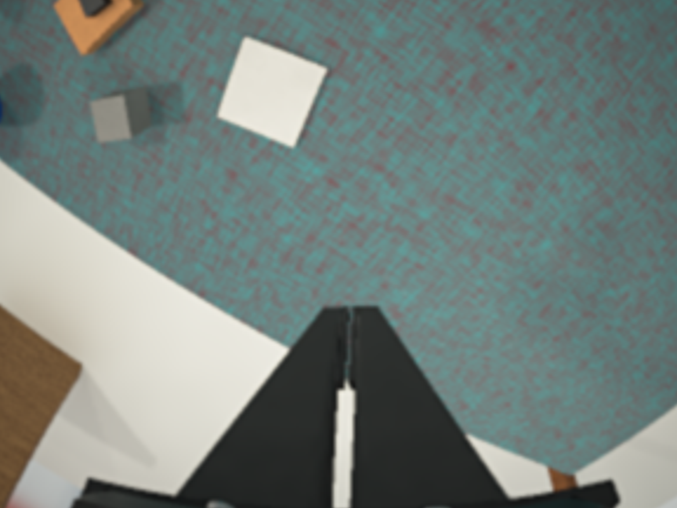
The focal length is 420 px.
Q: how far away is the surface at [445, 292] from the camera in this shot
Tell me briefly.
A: I'd say 0.463 meters.
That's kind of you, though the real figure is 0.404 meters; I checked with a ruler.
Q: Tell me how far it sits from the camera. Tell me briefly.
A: 0.404 meters from the camera.
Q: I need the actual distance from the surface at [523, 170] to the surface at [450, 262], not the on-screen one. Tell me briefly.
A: Straight line: 0.111 meters.
